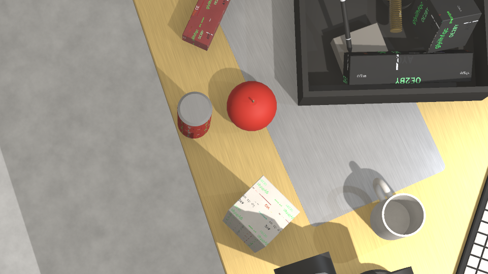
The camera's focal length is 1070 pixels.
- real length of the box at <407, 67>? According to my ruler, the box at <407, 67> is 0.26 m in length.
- 0.26 m
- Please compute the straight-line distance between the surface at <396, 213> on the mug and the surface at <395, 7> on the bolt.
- Approximately 0.42 m
